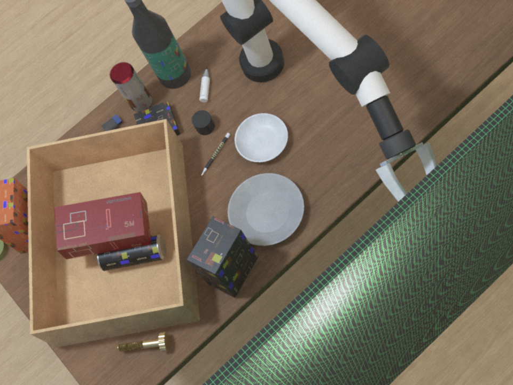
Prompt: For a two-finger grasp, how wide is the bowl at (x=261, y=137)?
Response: Approx. 0.11 m.

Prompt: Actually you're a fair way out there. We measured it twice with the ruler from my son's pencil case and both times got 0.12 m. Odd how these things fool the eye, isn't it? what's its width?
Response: 0.12 m.

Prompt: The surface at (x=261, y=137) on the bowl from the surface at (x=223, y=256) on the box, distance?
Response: Approx. 0.38 m.

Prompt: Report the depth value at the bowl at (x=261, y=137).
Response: Approx. 1.93 m.

